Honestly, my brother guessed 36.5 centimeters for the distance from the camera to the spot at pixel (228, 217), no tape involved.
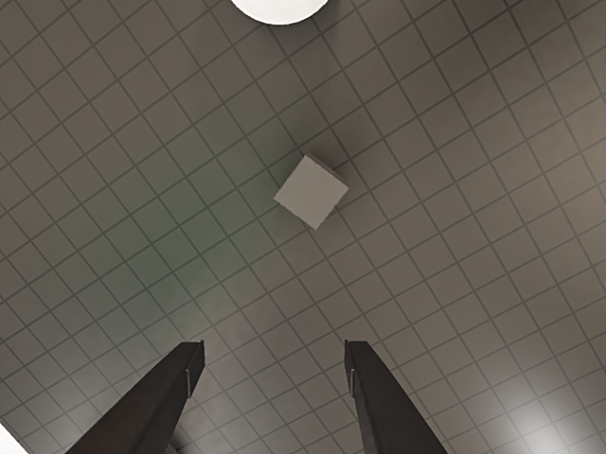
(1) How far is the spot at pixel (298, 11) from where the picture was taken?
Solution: 23.9 centimeters
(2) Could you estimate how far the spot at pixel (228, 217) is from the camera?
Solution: 29.3 centimeters
